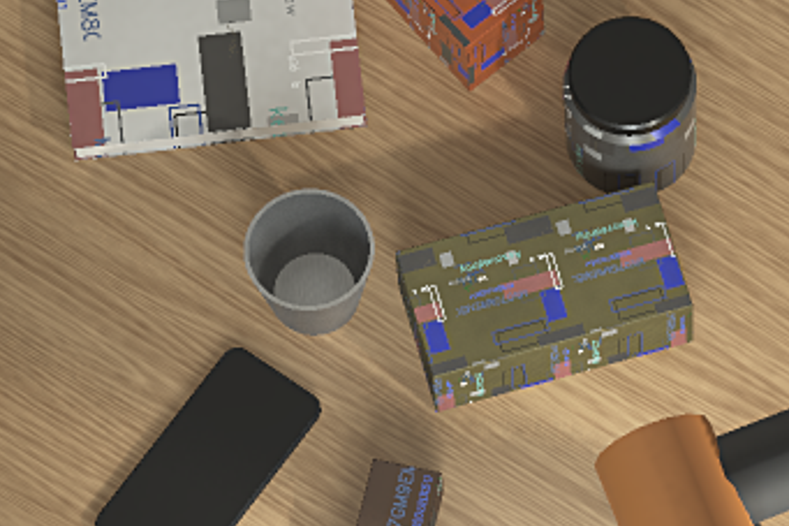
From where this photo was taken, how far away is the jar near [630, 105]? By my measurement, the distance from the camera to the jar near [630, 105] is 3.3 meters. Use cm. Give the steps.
Depth ≈ 330.0 cm (your figure)
Answer: 330.0 cm
